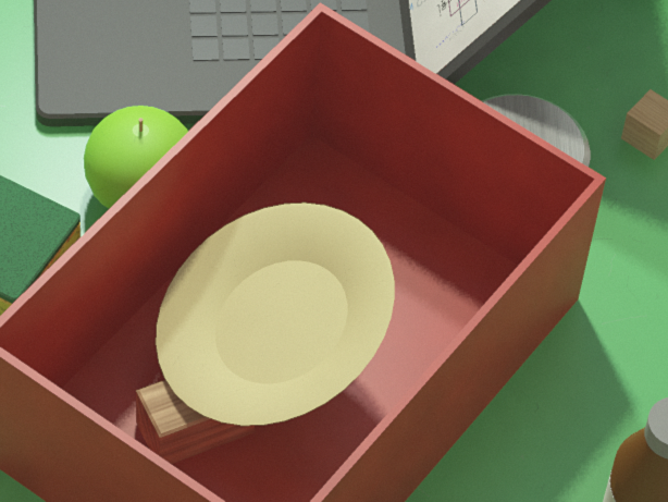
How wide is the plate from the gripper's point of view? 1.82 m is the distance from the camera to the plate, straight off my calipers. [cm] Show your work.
Depth: about 182.0 cm (your figure)
Edge pixels: (171, 387), (378, 241)
Apparent size = sqrt((378 - 171)^2 + (387 - 241)^2) = 253 px
Focal length: about 2810 px
Physical size = depth * apparent size / focal length = 182.0 * 253 / 2810 = 16.4 cm
